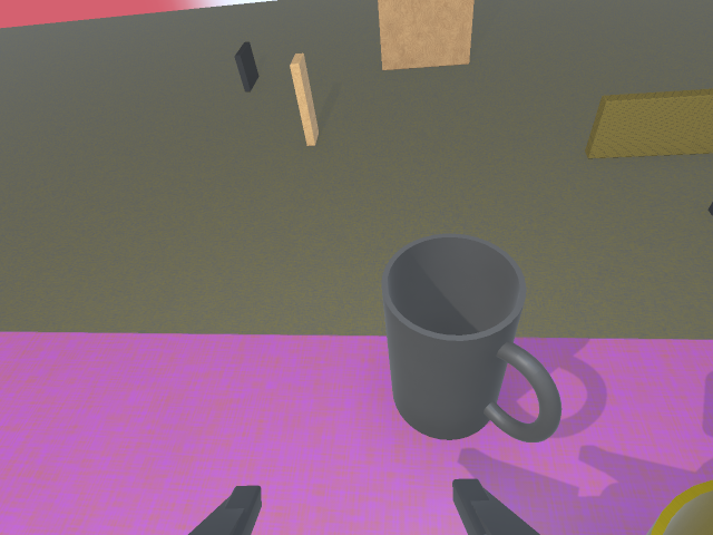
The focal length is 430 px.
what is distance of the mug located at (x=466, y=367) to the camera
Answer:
21.1 cm.
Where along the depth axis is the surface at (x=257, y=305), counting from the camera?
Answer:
151.6 cm.
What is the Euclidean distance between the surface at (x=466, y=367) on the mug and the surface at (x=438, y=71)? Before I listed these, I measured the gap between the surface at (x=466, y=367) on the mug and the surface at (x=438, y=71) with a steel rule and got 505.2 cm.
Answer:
505.2 cm.
